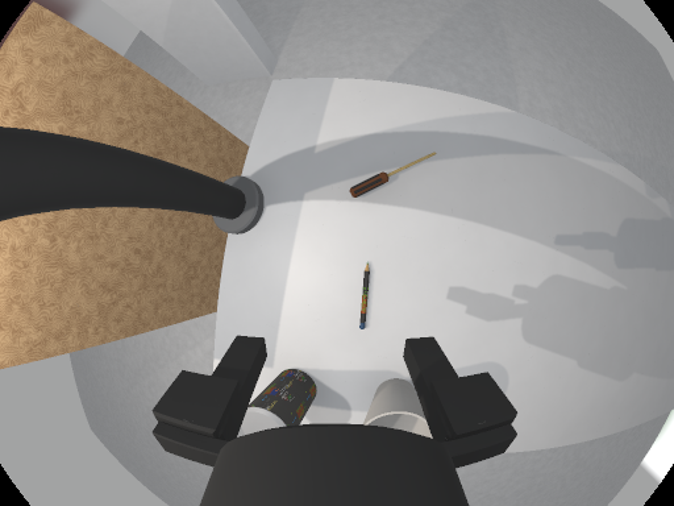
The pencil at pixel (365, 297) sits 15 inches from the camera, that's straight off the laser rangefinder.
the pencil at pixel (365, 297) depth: 15 inches
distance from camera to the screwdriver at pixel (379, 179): 14.5 inches
